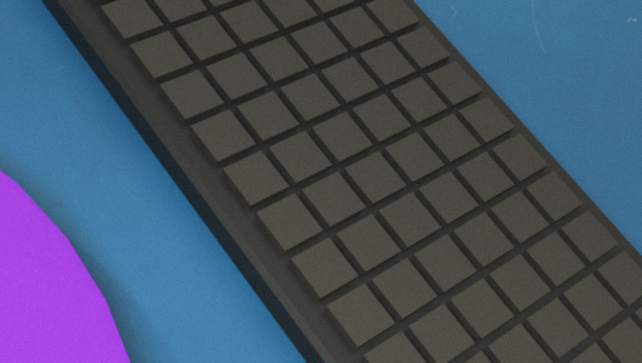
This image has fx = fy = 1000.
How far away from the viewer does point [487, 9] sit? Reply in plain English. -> It's 17 in away.
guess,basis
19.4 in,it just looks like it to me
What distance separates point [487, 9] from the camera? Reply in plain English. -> The depth is 17 in.
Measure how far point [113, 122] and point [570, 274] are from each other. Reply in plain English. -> Somewhere around 6.5 in.
